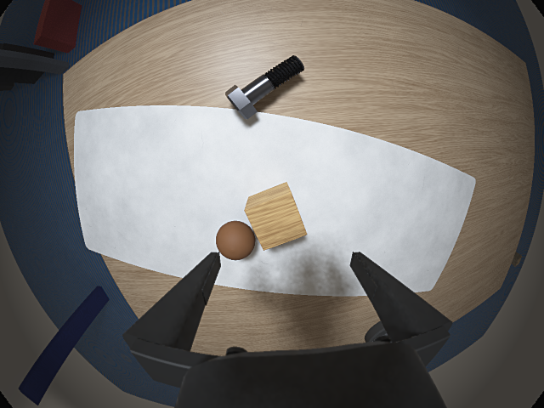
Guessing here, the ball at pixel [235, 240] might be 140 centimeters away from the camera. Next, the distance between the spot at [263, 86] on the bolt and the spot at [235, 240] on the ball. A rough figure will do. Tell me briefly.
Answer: Around 15 centimeters, point to point.
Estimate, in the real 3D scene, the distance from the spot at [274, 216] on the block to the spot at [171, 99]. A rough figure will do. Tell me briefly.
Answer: approx 17 centimeters
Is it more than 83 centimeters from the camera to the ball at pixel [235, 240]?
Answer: No
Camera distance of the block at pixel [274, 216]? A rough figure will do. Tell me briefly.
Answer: It's about 18 centimeters away.
